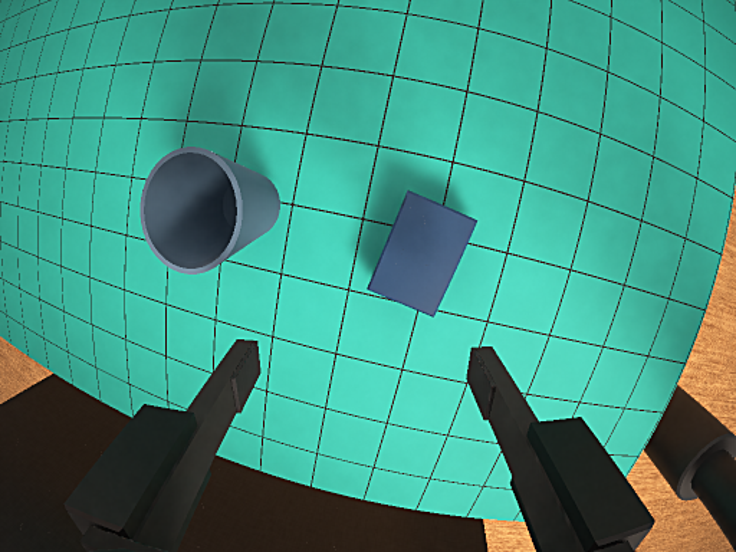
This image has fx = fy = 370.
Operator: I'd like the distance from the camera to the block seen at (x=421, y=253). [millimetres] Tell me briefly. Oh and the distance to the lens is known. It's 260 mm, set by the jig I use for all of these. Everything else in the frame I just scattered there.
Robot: Relative to the camera, the block seen at (x=421, y=253) sits at a depth of 260 mm.
